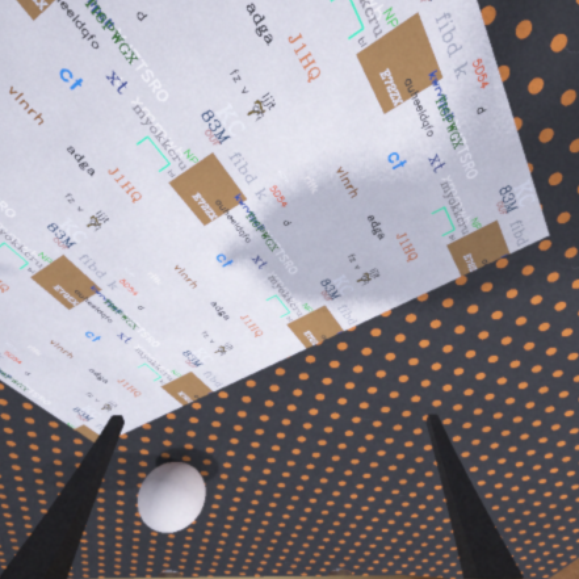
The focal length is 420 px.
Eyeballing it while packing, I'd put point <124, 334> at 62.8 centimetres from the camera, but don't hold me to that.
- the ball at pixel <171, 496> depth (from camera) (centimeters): 26.2
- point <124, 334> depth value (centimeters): 23.1
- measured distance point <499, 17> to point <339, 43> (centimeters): 5.6
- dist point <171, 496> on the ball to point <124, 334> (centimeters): 11.1
